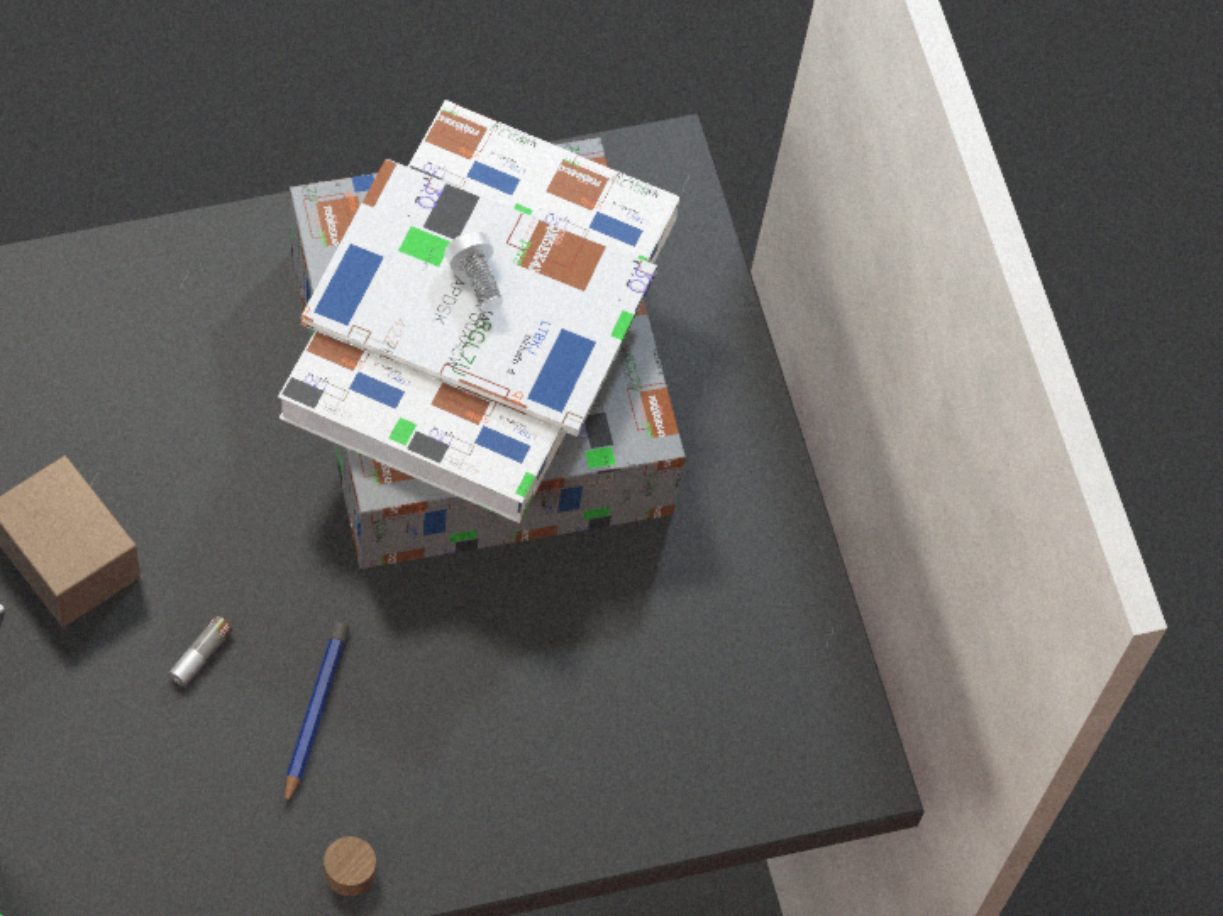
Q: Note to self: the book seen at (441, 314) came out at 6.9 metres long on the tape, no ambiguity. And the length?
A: 6.9 metres can't be right. It looks like about 0.19 metres.
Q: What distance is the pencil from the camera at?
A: 2.03 metres
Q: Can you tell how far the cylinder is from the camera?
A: 1.98 metres
